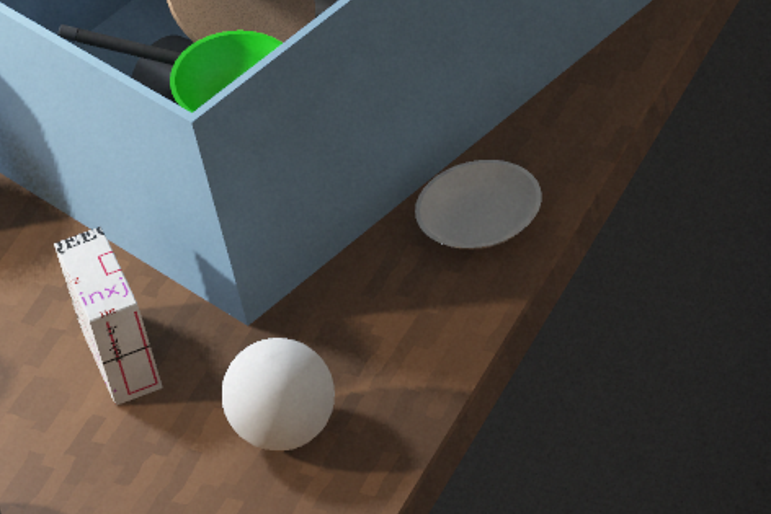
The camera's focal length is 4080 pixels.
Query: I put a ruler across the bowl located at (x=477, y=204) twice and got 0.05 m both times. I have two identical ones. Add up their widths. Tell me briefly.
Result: That would be 0.1 m.
